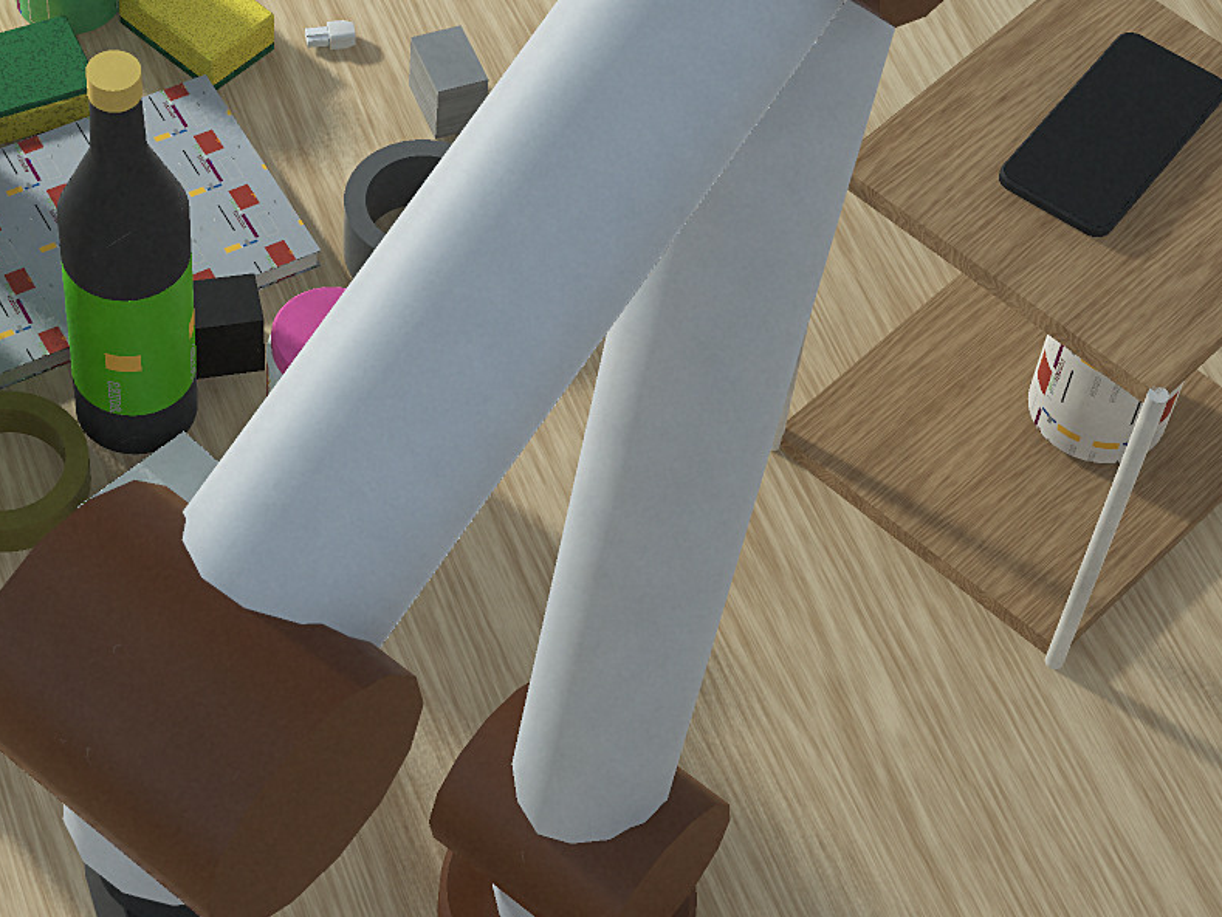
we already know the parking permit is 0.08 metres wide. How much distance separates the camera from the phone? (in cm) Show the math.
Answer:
Physical size ~ 6.9 cm
Edge pixels: (1067, 94), (1159, 172)
Apparent size = sqrt((1159 - 1067)**2 + (172 - 94)**2) = 121 px
Focal length ~ 3040 px
Depth = focal length * physical size / apparent size = 3040 * 6.9 / 121 = 173.4 cm
